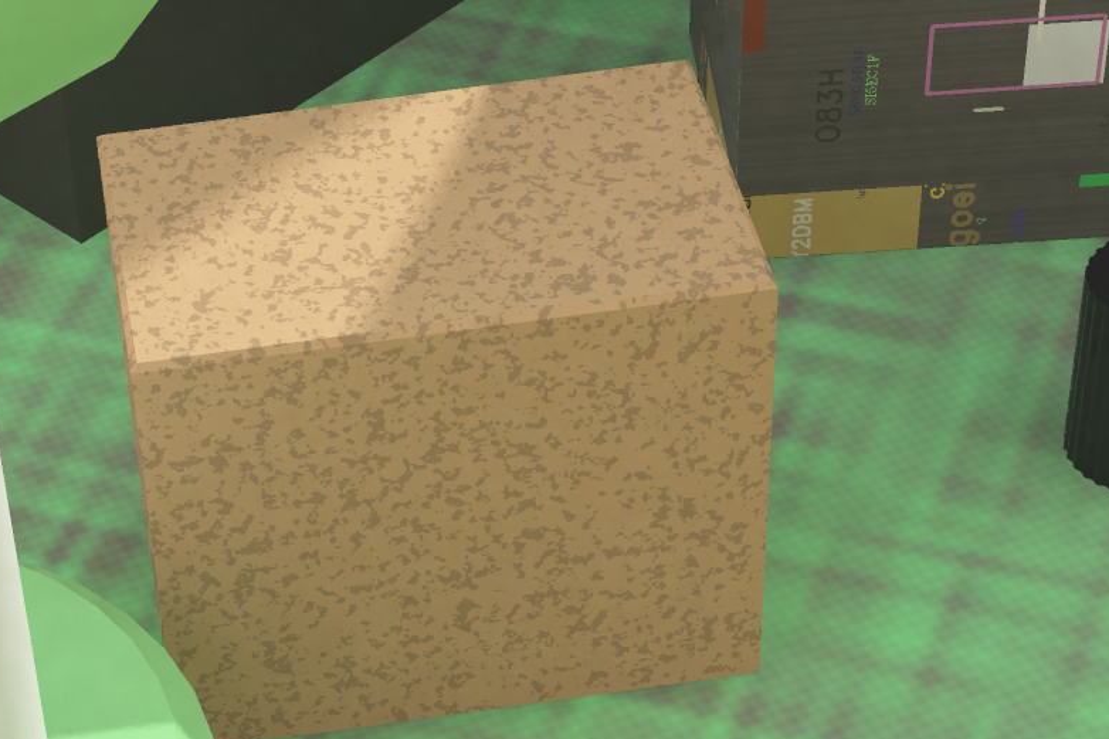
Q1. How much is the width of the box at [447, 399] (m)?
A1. 0.073

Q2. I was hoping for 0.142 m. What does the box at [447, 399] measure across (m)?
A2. 0.073

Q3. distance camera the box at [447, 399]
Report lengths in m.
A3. 0.366

